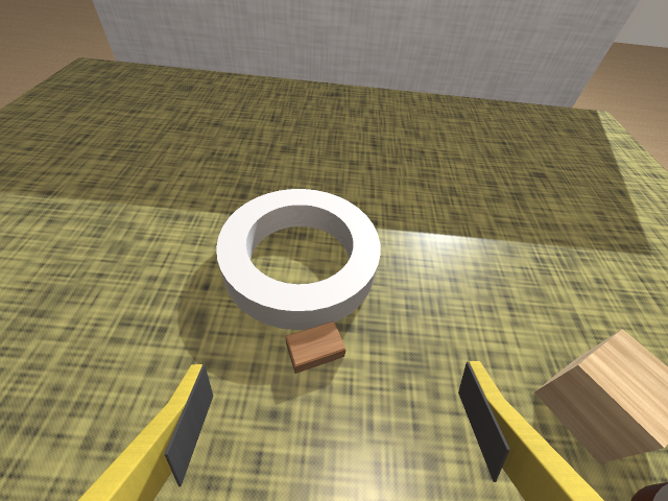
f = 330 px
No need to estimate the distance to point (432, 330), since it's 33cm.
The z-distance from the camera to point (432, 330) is 33cm.
